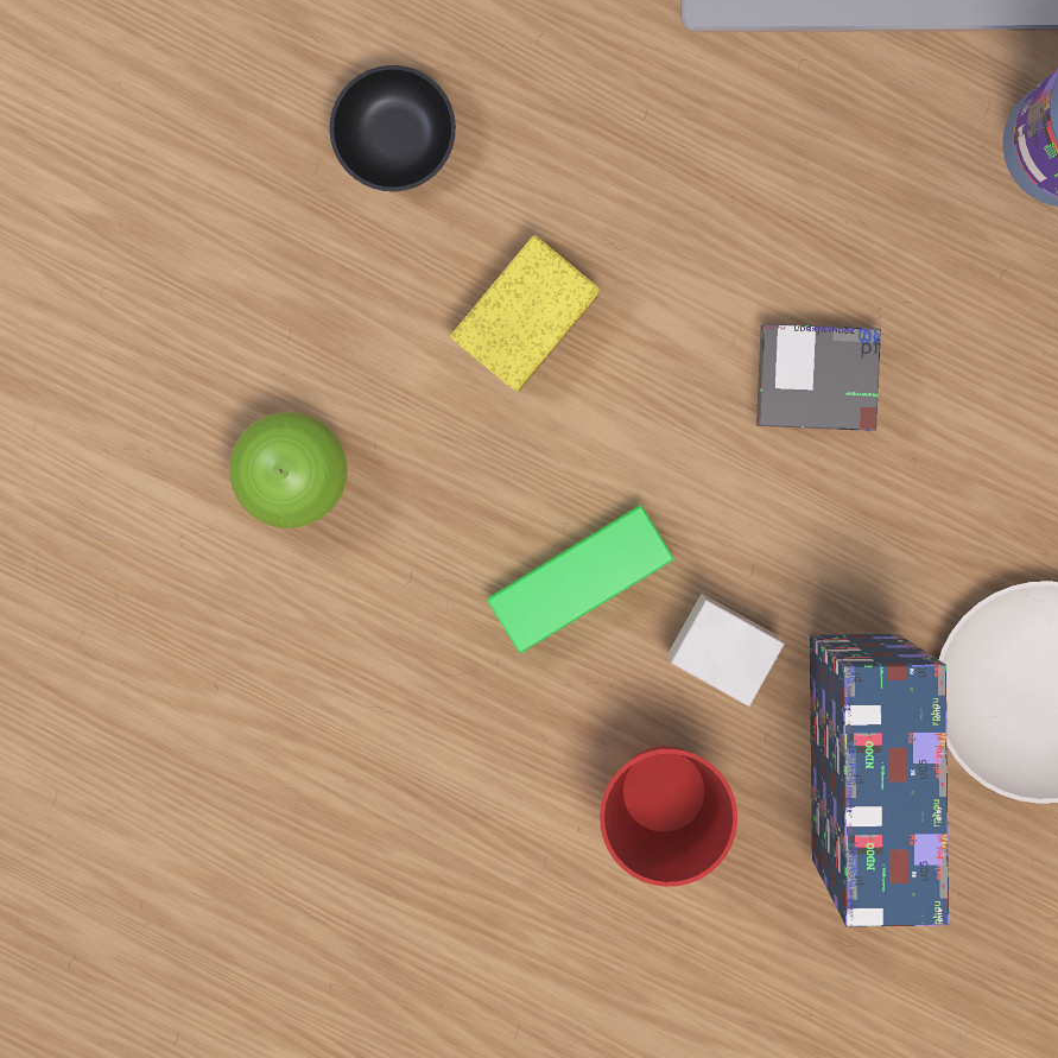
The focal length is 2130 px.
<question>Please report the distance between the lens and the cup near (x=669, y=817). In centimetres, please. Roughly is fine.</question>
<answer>148 centimeters</answer>
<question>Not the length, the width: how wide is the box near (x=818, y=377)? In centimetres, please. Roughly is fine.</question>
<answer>8 centimeters</answer>
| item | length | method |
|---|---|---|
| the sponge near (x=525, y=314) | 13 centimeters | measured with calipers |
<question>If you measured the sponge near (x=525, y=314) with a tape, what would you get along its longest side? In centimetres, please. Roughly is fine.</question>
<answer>13 centimeters</answer>
